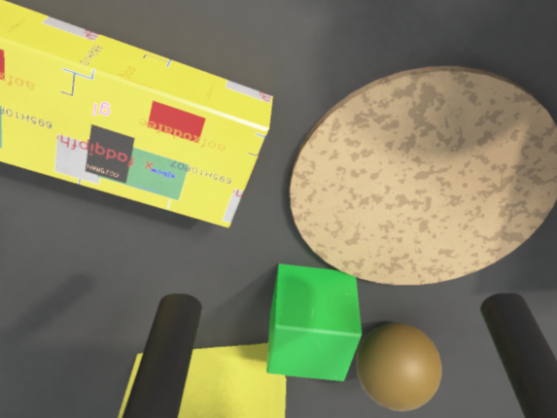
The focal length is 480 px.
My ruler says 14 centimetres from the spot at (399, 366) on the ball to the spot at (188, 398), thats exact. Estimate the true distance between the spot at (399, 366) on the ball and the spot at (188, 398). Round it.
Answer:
14 centimetres
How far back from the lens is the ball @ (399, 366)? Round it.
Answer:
28 centimetres
